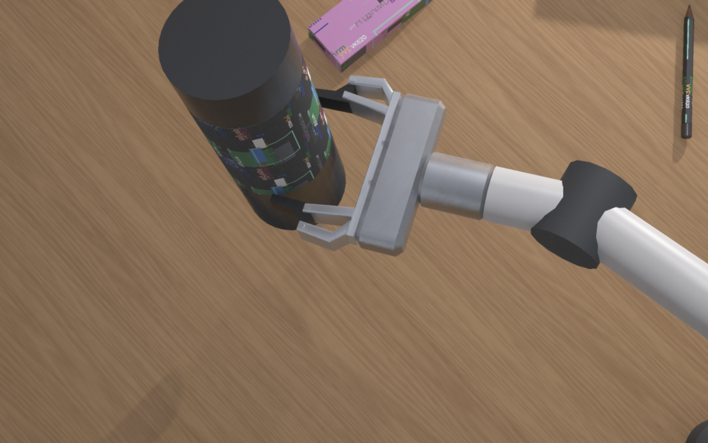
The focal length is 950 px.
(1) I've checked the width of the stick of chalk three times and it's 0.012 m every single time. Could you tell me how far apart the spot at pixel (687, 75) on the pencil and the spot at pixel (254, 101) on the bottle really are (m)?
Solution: 0.55 m
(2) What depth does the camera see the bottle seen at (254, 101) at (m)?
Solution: 0.61 m
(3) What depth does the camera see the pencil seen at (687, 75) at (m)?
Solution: 0.97 m
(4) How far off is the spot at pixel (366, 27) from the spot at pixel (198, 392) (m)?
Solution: 0.4 m
